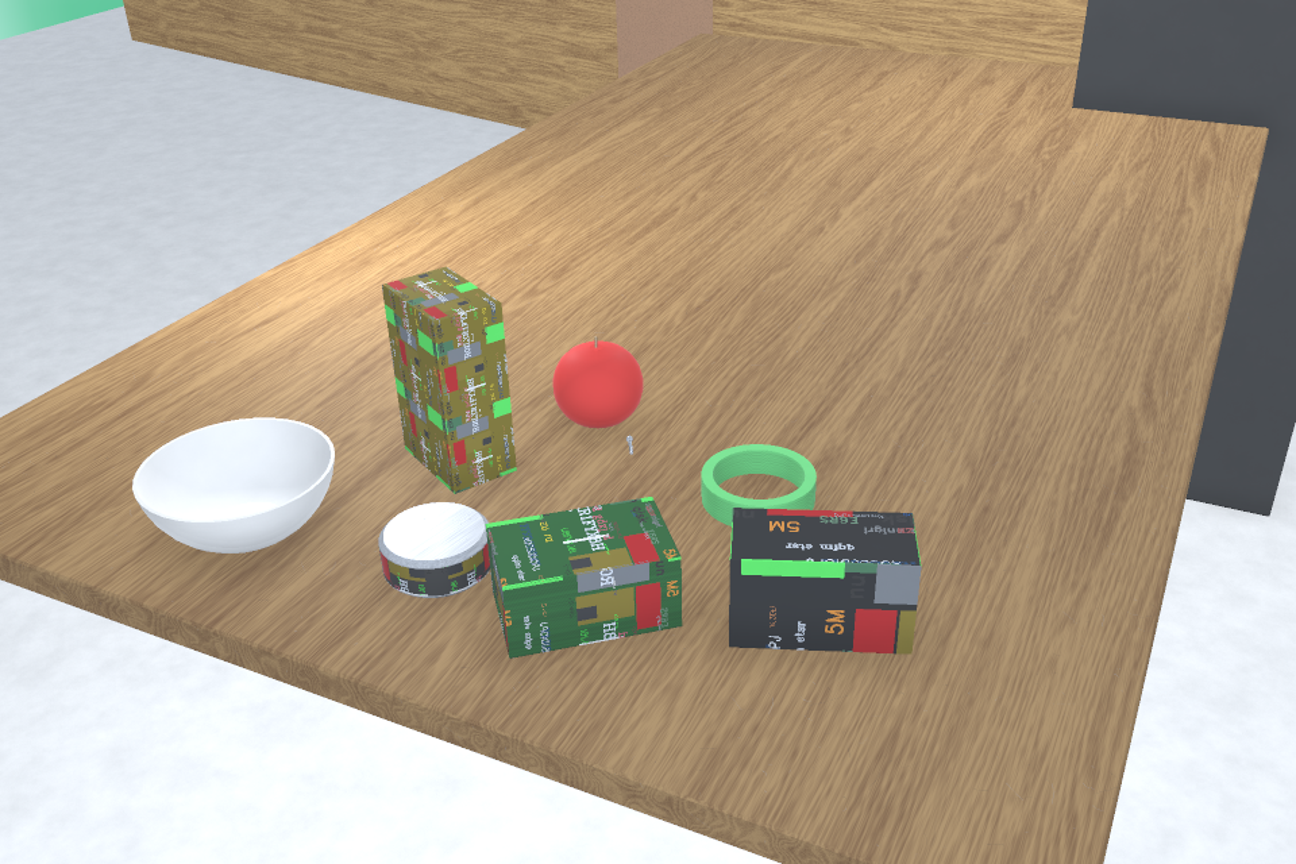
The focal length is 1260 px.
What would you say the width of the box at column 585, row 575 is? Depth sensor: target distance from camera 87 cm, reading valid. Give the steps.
Distance from the camera = 87.0 cm (your figure)
Opposite edges: (493, 592), (680, 560)
Apparent span = √((680 − 493)² + (592 − 560)²) = 190 px
Actual span = distance from the camera × apparent span ÷ focal length = 87.0 × 190 ÷ 1260 = 13.1 cm
